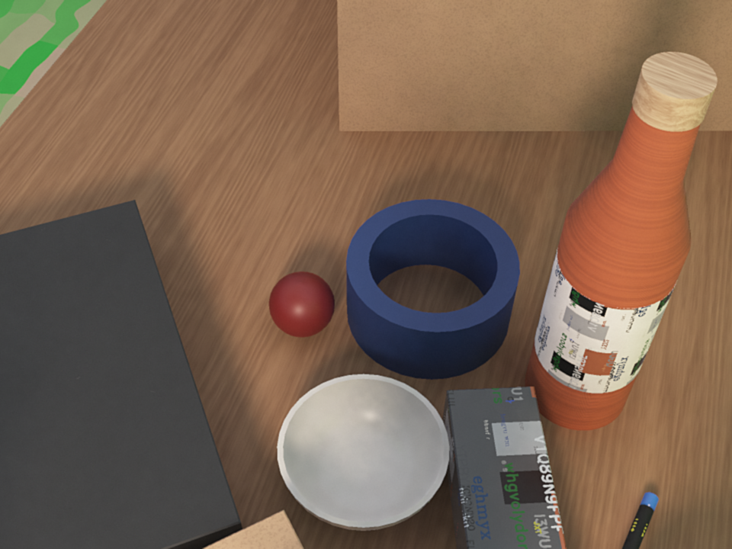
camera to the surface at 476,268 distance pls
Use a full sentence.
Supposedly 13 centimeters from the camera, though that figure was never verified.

The camera sees the surface at 476,268 at a depth of 59 centimeters.

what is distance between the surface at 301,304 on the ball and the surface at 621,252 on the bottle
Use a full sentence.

The distance from the surface at 301,304 on the ball to the surface at 621,252 on the bottle is 20 centimeters.

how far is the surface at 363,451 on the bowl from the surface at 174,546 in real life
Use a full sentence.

As the crow flies, the surface at 363,451 on the bowl to the surface at 174,546 is 12 centimeters.

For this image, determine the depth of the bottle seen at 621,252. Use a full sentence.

The bottle seen at 621,252 sits 43 centimeters from the camera.

